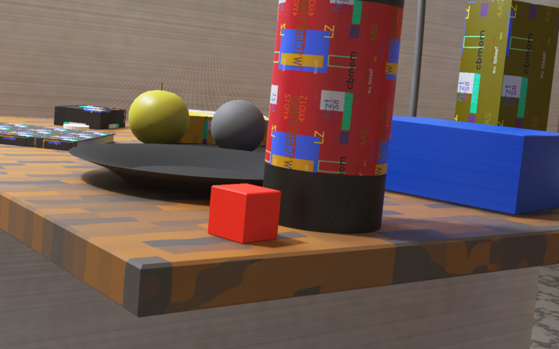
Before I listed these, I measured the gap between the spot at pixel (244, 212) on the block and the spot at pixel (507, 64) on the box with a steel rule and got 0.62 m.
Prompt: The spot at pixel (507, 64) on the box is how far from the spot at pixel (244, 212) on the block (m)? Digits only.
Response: 0.62

